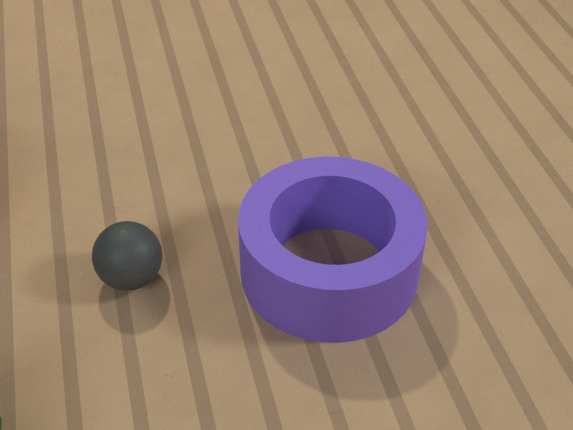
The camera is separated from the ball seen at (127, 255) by 492 millimetres.
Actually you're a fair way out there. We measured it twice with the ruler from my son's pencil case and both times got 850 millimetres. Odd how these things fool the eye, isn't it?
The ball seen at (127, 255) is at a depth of 850 millimetres.
